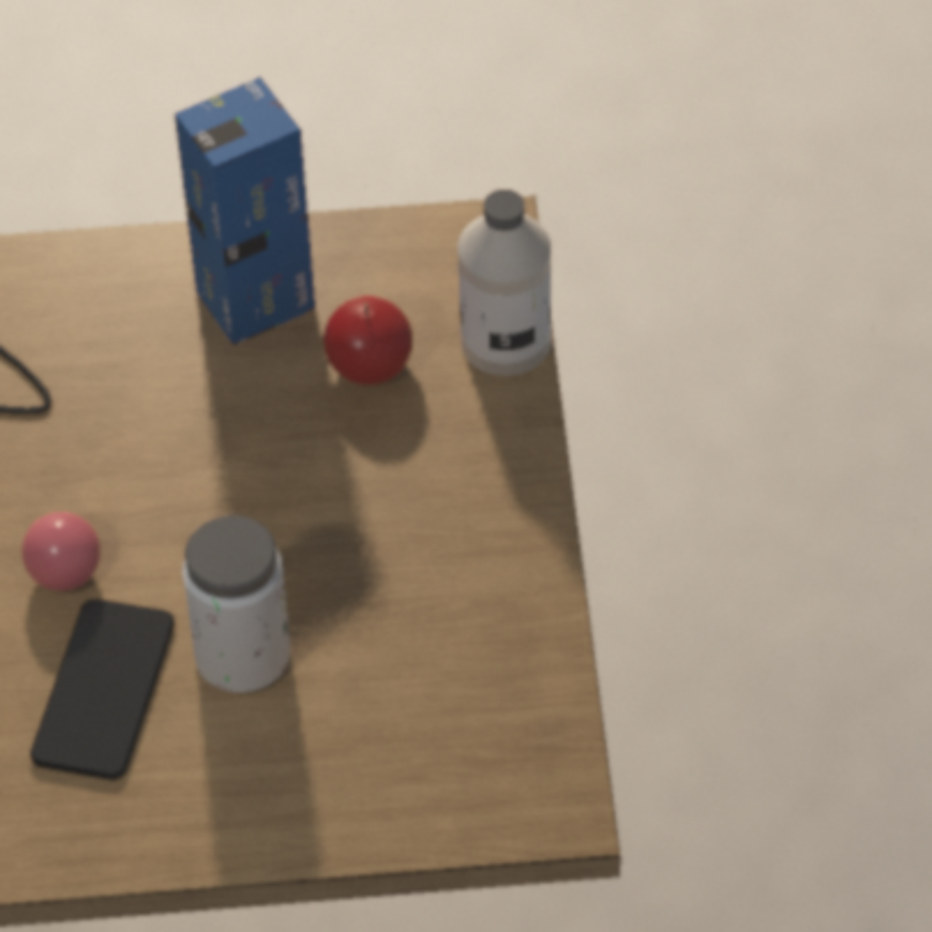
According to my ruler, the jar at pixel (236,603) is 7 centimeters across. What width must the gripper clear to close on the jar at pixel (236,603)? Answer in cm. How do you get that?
Physical span: about 7.0 cm, as given
No estimate is needed, so the answer is 7.0 cm.
